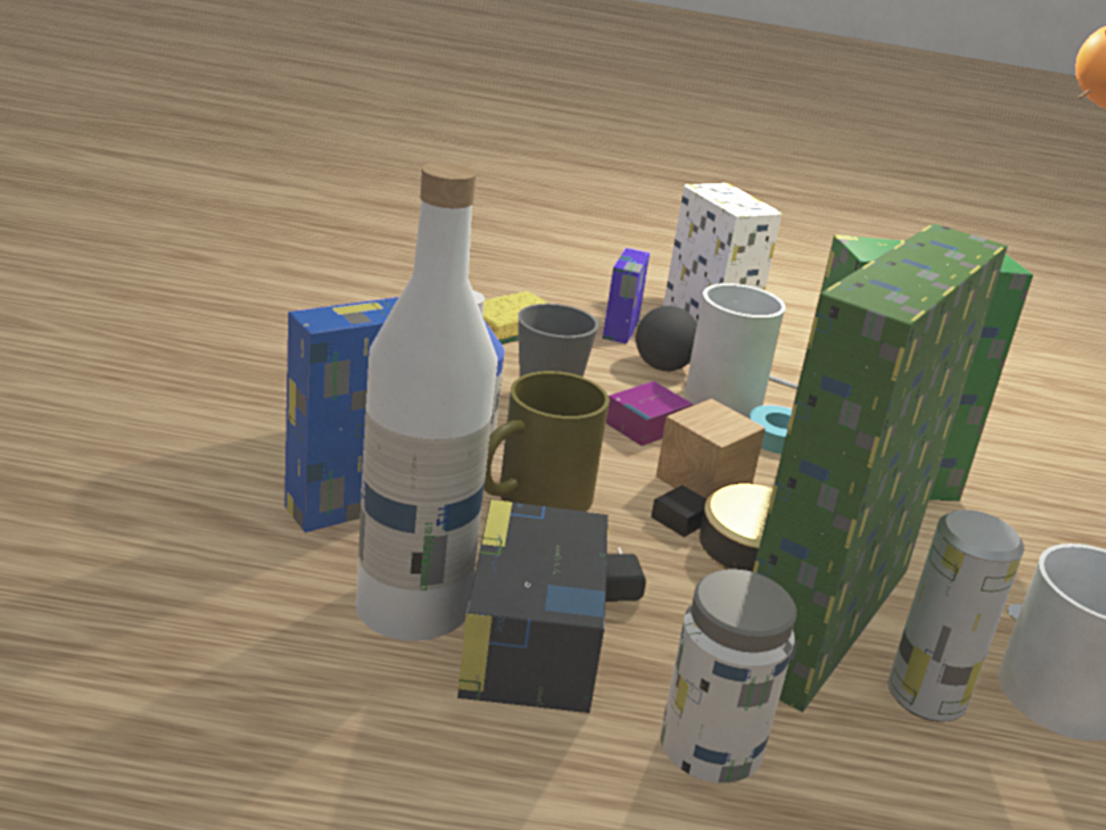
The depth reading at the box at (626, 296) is 1155mm.
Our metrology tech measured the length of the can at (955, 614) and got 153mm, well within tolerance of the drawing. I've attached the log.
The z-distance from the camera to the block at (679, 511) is 949mm.
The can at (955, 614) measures 57mm across.
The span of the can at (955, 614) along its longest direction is 153mm.
